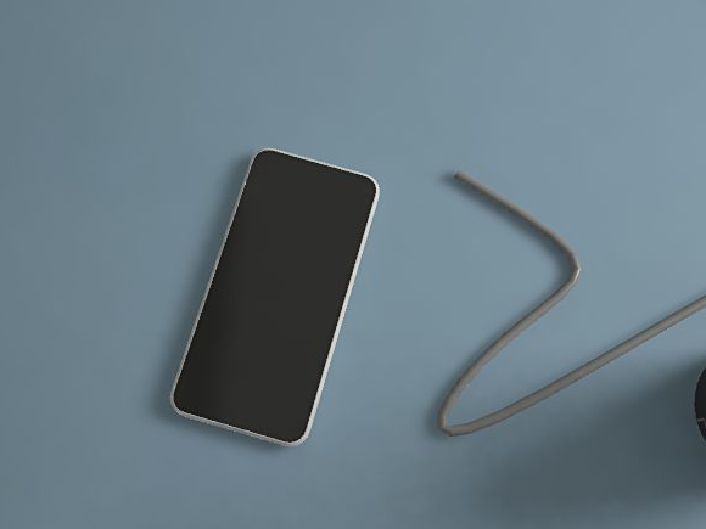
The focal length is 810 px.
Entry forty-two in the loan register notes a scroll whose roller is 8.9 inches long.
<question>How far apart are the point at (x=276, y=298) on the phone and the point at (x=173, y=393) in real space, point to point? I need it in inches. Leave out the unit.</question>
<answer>2.9</answer>
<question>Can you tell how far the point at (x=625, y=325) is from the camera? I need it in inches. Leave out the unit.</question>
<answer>17.9</answer>
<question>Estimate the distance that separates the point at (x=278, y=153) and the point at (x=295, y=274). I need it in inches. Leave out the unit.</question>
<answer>2.9</answer>
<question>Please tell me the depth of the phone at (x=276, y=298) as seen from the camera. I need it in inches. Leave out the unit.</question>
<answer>17.5</answer>
